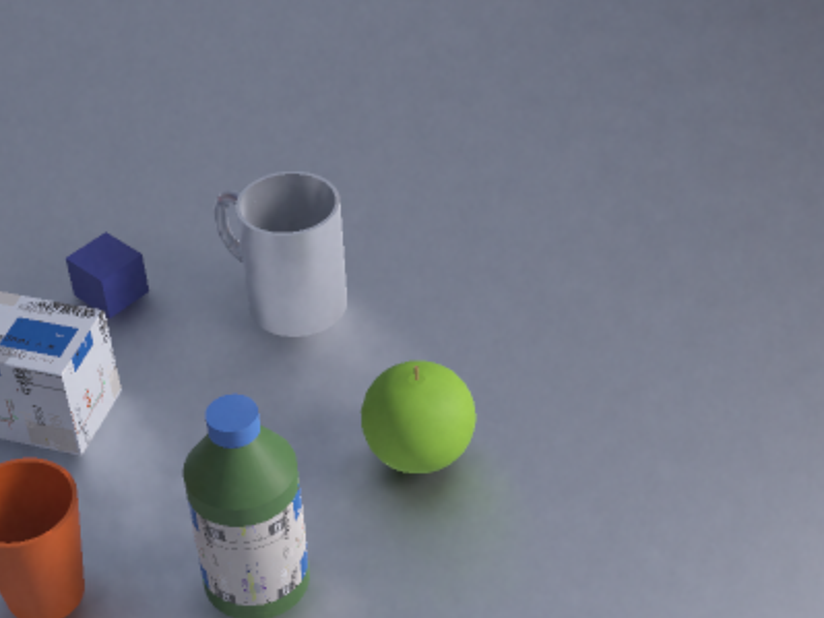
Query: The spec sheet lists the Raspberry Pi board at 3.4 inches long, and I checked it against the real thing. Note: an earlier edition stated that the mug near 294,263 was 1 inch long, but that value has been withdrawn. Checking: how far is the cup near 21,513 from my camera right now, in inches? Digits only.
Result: 38.9
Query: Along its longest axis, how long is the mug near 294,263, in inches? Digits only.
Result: 4.6
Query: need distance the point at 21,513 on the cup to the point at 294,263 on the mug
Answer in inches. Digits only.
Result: 10.4
